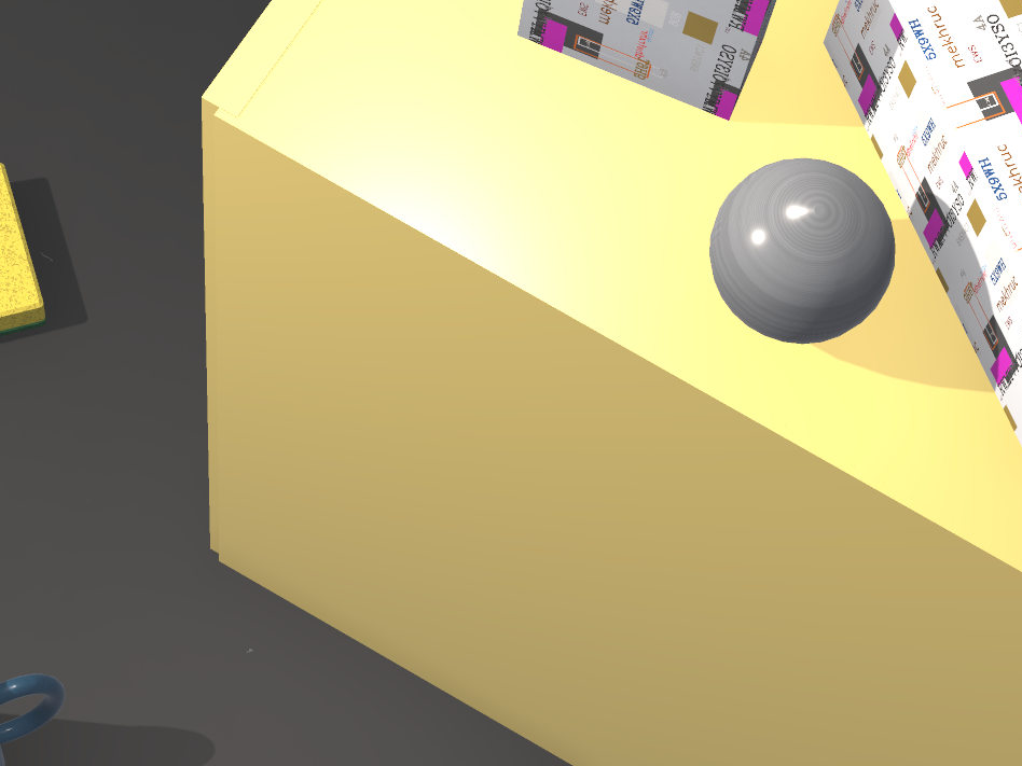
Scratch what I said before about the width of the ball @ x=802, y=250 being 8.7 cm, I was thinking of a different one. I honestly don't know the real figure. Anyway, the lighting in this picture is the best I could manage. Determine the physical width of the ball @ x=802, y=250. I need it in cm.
Maybe 6.5 cm.

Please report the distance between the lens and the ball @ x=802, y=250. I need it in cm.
About 101.9 cm.

